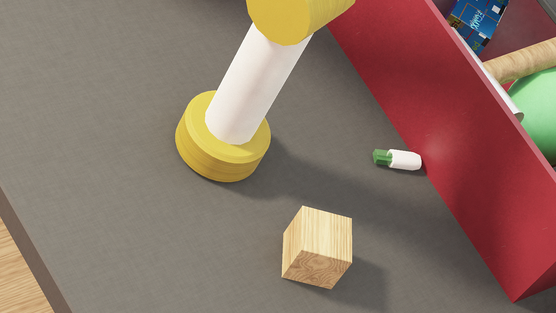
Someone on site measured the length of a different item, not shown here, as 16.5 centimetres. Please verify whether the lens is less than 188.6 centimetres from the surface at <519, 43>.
yes
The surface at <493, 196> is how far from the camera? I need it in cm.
103.6 centimetres
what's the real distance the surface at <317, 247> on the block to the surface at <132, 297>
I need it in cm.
14.9 centimetres
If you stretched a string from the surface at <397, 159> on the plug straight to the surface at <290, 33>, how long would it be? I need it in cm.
25.1 centimetres
